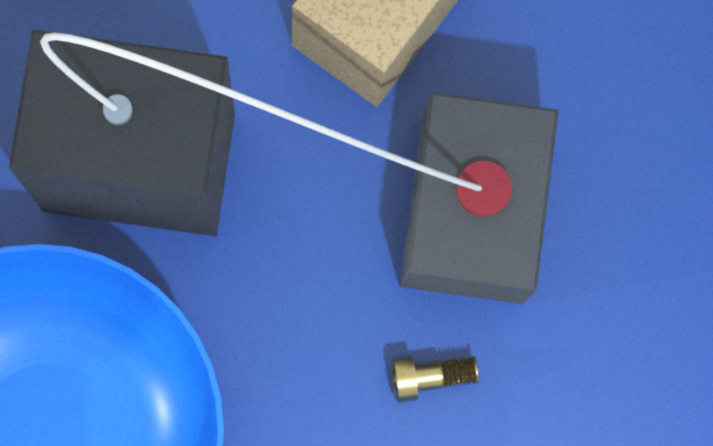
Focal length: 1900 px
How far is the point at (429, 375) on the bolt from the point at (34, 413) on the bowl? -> Just about 8.5 in.
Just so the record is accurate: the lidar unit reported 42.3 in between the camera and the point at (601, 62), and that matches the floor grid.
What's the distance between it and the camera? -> From what you told me, 42.3 in.
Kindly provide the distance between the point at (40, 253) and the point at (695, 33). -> I get 15.2 in.
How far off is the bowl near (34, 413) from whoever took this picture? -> It's 40.5 in away.
